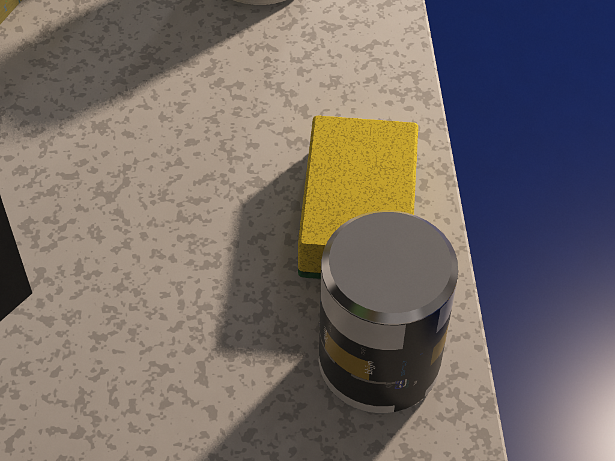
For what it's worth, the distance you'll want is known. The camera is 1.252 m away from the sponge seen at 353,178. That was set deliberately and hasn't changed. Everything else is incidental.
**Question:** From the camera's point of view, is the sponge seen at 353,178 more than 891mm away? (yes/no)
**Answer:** Yes.

